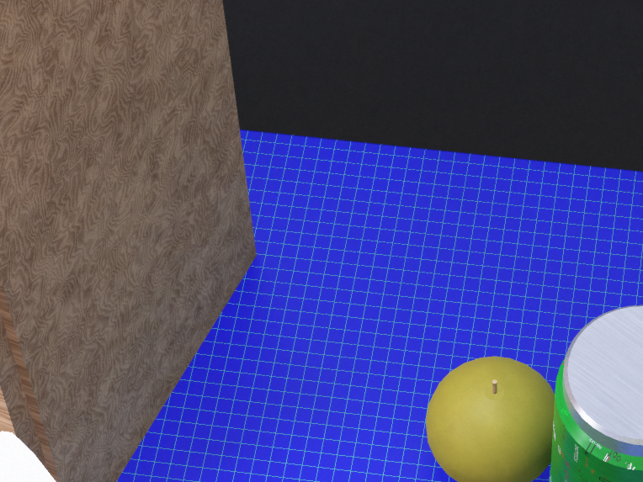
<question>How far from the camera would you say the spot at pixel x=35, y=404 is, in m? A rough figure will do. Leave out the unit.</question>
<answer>1.15</answer>
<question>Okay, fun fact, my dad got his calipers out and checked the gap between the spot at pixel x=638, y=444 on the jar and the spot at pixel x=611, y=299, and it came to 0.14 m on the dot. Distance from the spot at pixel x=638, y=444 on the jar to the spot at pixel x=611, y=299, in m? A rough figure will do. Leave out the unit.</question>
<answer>0.14</answer>
